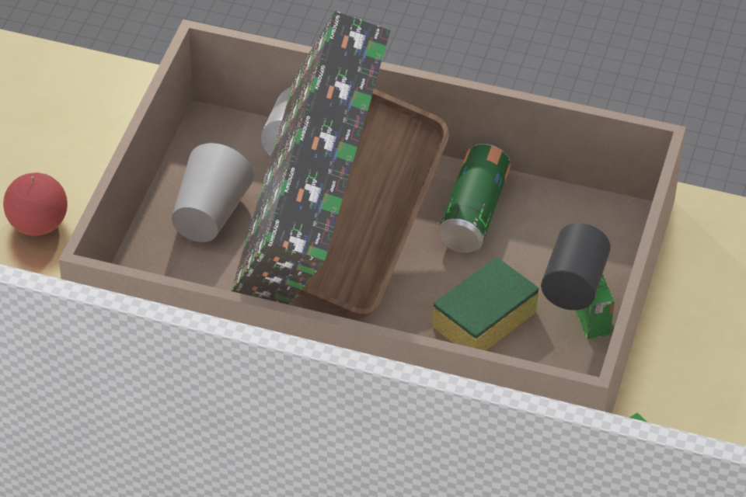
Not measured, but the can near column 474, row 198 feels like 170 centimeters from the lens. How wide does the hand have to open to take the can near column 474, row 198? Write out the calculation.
Depth ~ 285.2 cm
Opposite edges: (452, 190), (495, 206)
Size in pixels = sqrt((495 - 452)**2 + (206 - 190)**2) = 46 px
Focal length ~ 2510 px
Real size = depth * size in pixels / focal length = 285.2 * 46 / 2510 = 5.2 cm
